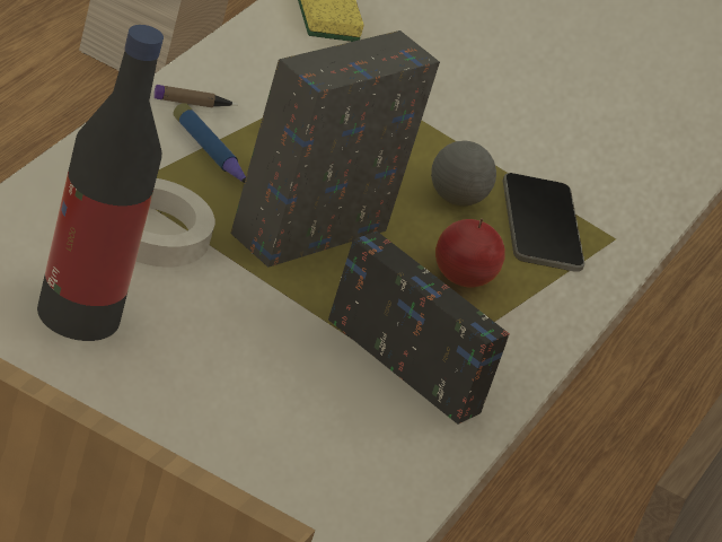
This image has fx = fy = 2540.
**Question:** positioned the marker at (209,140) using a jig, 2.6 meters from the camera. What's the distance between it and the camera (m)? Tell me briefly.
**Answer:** According to the information above, 2.6 meters.

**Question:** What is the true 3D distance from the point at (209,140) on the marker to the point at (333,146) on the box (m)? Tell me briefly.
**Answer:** It comes to 0.2 meters.

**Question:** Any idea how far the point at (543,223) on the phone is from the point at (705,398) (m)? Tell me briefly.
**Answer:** I get 1 meter.

